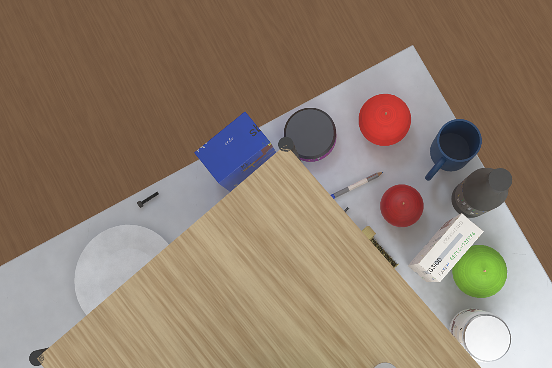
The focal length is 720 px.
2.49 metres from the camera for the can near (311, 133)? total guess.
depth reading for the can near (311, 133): 1.15 metres
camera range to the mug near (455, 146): 1.16 metres
